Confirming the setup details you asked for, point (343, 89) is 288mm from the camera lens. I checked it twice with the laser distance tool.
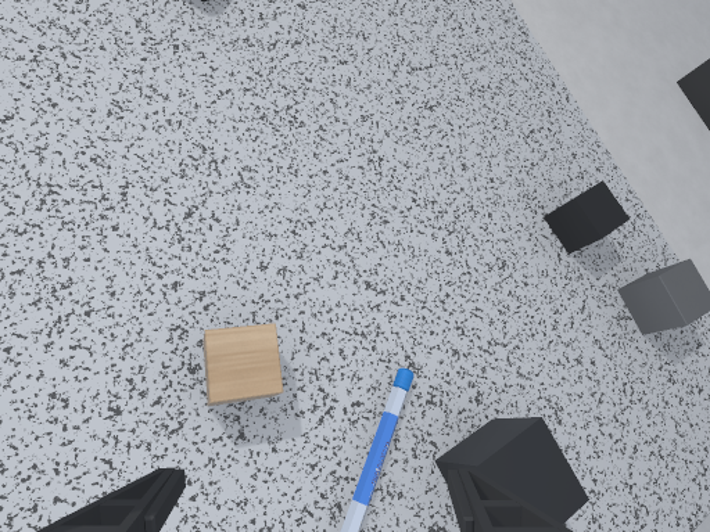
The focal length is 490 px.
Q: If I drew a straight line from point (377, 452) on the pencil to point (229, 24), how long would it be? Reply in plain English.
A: It comes to 241mm.
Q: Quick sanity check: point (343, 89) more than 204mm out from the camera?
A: Yes.
